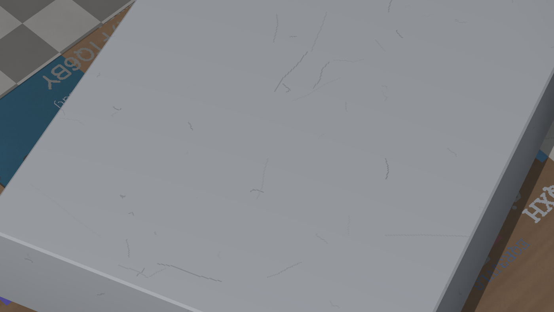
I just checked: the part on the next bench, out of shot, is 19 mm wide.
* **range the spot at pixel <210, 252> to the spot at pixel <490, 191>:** 95 mm
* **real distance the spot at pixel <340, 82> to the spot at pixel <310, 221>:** 61 mm
